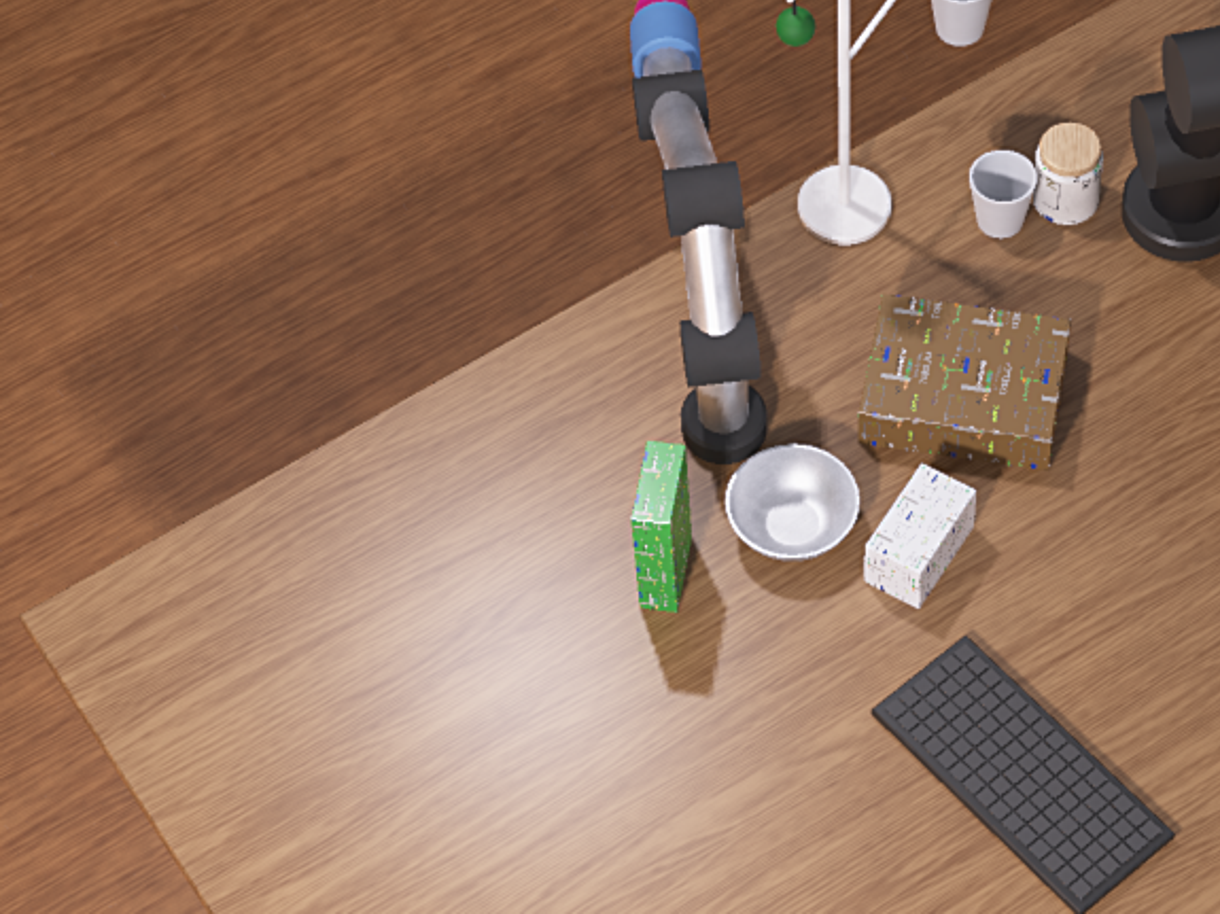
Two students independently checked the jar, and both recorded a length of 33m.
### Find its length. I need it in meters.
About 0.11m, going by the photo. Is 33m a typo?

